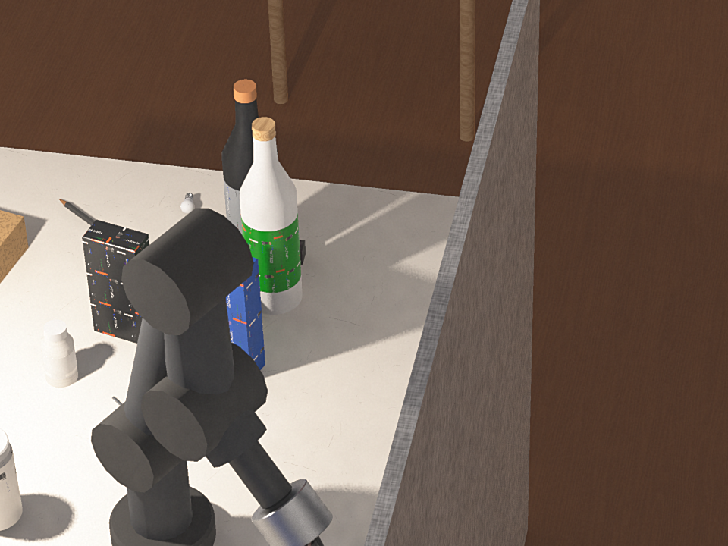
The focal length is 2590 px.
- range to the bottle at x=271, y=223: 3.43 m
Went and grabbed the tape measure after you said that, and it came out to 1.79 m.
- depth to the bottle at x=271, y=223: 1.79 m
